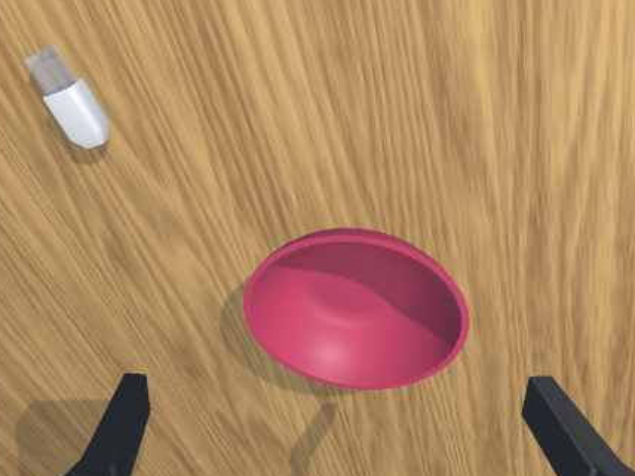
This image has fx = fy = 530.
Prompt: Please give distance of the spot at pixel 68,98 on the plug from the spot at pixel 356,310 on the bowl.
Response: Somewhere around 157 mm.

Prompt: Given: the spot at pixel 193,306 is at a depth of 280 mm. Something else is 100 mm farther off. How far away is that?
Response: That comes to 380 mm.

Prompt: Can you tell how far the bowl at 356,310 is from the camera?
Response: 260 mm.

